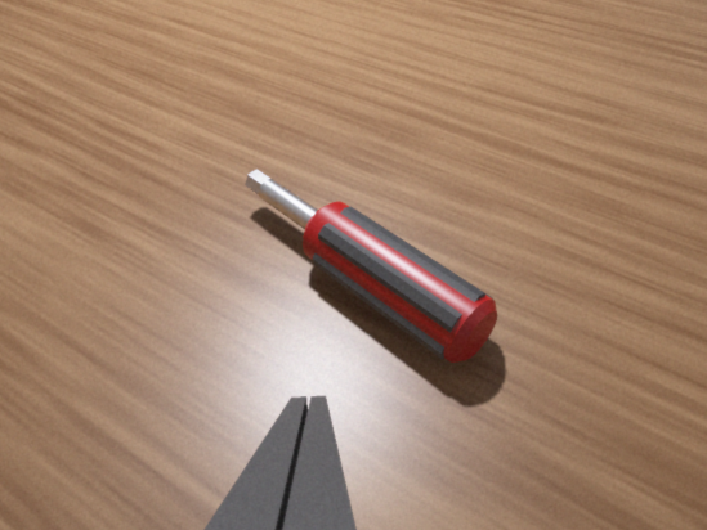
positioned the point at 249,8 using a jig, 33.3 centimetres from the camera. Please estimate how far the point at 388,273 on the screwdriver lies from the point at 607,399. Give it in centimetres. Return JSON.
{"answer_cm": 6.9}

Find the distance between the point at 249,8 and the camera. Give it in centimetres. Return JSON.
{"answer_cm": 33.3}

